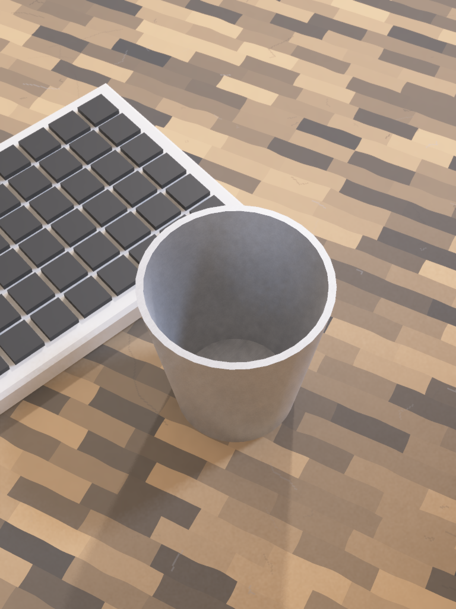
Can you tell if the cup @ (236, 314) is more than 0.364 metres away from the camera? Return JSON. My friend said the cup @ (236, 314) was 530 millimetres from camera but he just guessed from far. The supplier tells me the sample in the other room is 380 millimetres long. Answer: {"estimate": true}
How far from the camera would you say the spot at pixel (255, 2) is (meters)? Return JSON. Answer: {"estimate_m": 0.594}
